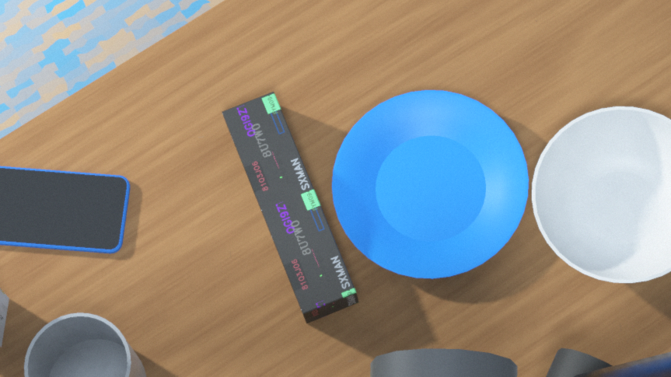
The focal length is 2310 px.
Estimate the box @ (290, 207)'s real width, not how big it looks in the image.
Looks like 0.05 m.
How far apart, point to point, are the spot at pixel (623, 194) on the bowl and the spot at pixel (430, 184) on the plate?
The distance is about 0.17 m.
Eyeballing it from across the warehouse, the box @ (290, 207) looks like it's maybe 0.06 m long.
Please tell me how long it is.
close to 0.21 m
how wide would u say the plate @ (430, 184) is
Roughly 0.18 m.
